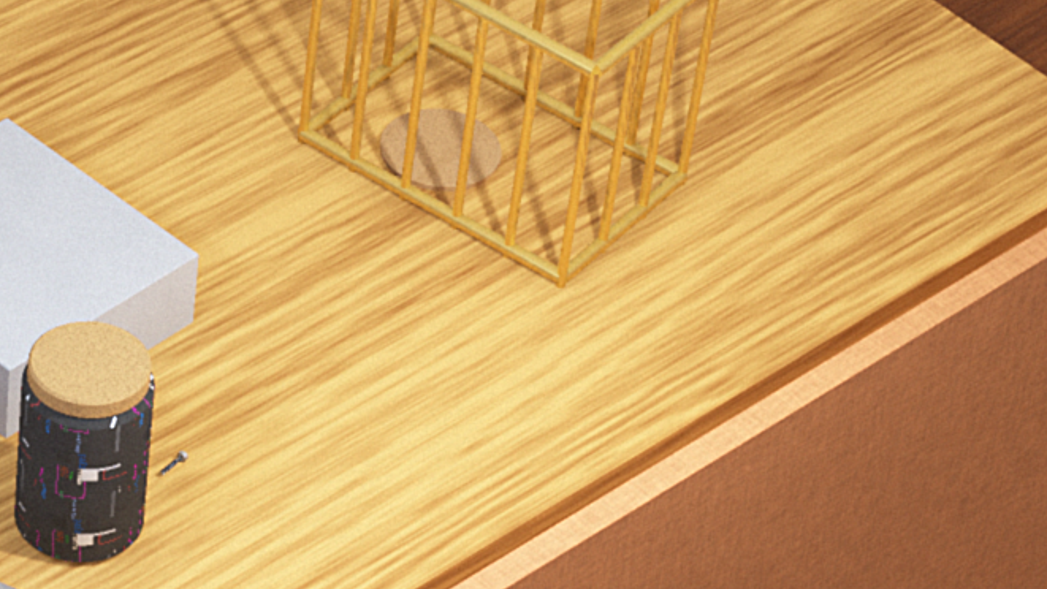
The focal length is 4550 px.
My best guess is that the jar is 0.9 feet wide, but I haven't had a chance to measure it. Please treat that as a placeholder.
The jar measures 0.3 feet across.
